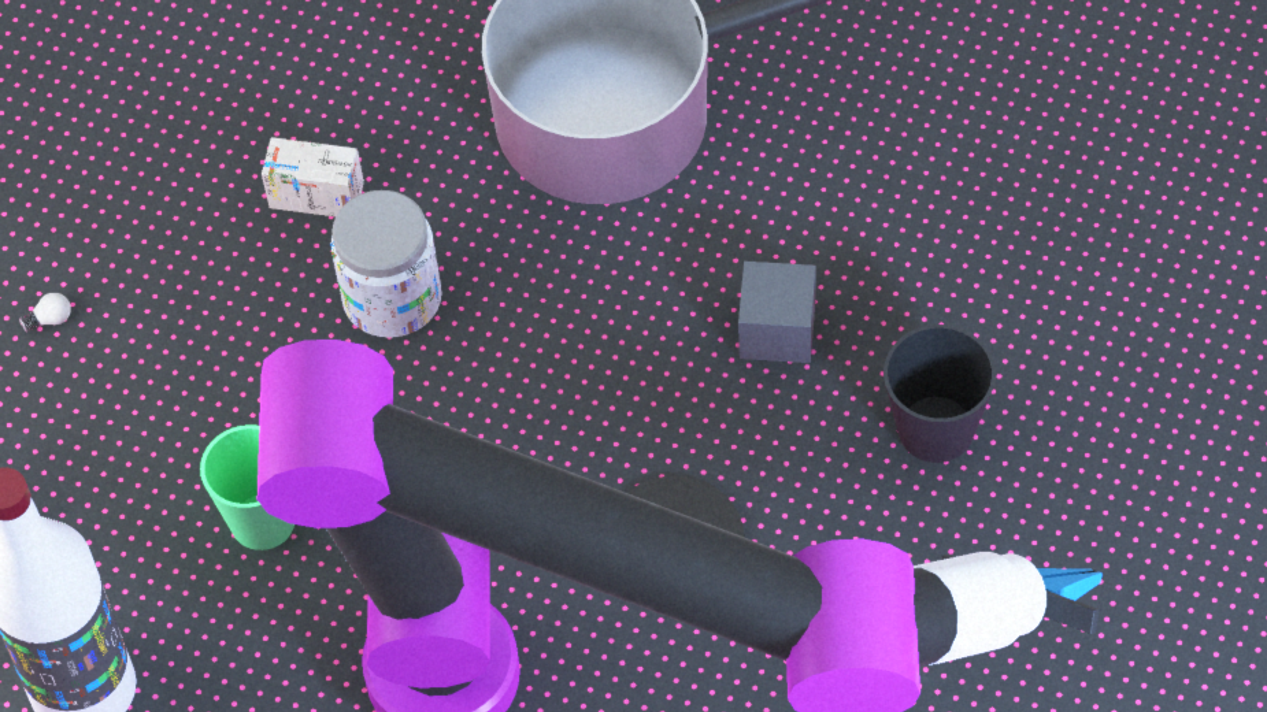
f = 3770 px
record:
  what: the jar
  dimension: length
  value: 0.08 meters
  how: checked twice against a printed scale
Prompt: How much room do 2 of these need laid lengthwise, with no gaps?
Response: 0.16 meters.

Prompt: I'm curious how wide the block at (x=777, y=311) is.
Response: 0.04 meters.

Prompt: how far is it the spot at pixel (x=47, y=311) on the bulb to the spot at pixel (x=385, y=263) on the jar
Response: 0.2 meters.

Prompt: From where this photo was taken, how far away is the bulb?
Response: 2.02 meters.

